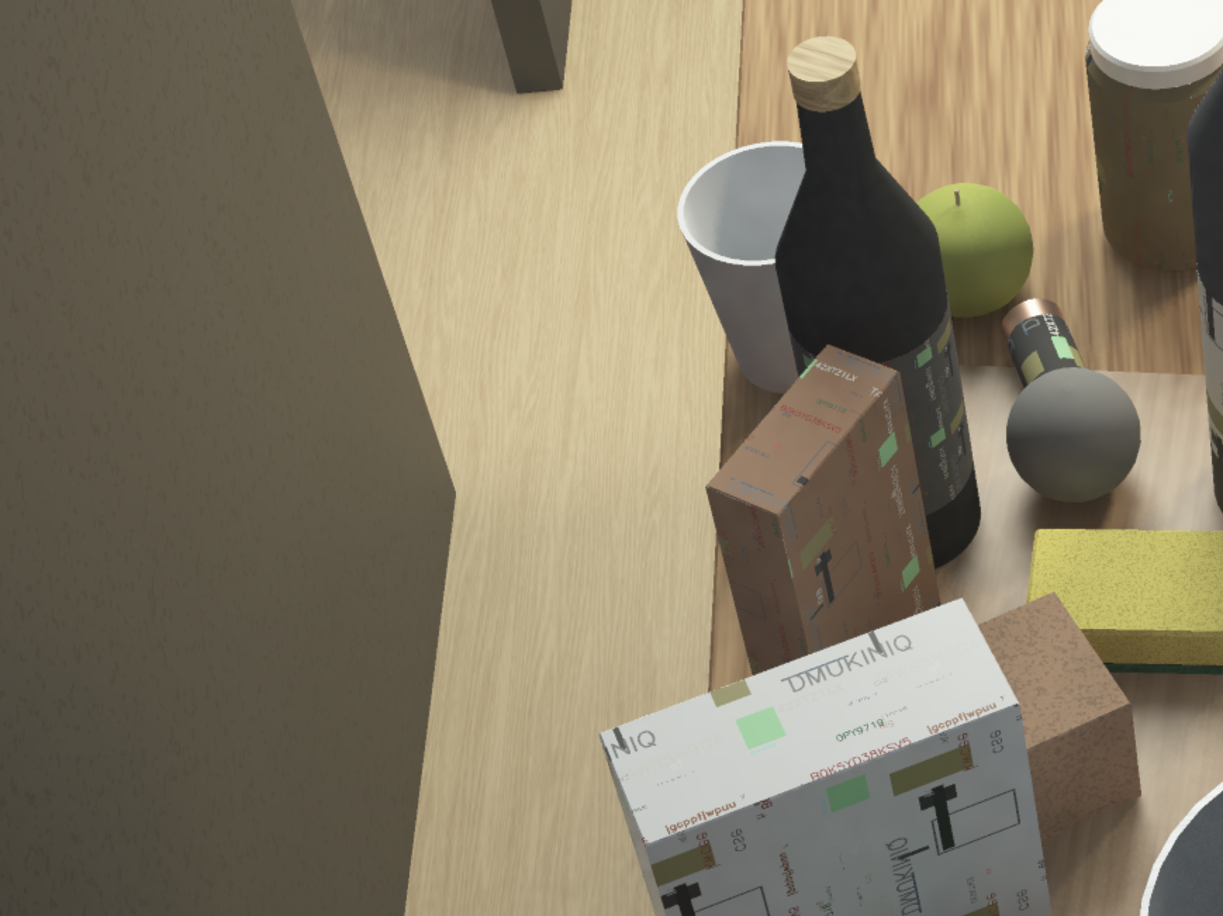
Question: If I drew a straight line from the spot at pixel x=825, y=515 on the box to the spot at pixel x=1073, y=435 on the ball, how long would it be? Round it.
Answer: 19 cm

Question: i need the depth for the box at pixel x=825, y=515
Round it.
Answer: 143 cm

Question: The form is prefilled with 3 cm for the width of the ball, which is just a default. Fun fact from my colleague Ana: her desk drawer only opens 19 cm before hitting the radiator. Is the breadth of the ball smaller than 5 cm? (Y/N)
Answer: N

